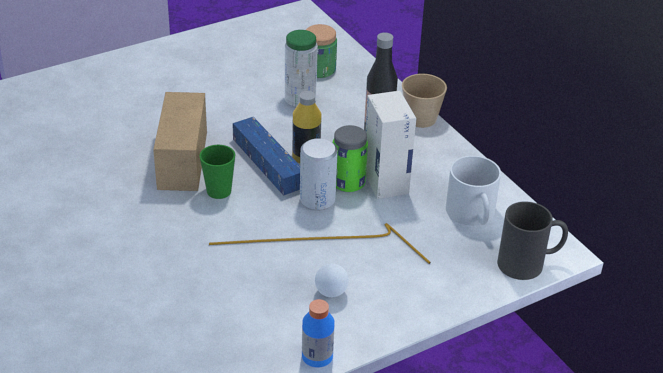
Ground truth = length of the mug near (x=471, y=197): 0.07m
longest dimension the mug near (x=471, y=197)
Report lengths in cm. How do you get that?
Actual span ~ 7.0 cm (your figure)
There's nothing to calculate: the length is 7.0 cm.
